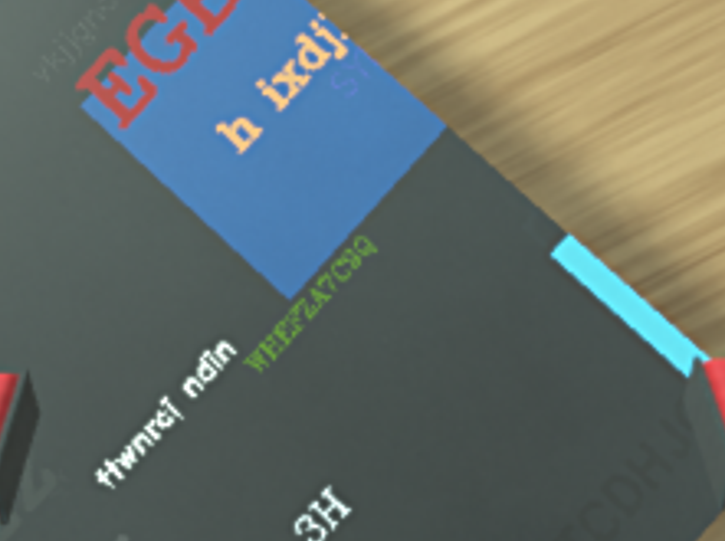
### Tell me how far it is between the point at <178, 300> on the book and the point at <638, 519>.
roughly 0.089 m

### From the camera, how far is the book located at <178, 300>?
roughly 0.192 m

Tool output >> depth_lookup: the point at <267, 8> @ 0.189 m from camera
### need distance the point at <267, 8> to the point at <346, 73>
roughly 0.019 m

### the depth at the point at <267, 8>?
0.189 m

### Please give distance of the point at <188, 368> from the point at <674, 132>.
roughly 0.109 m

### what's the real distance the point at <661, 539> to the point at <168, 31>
roughly 0.125 m

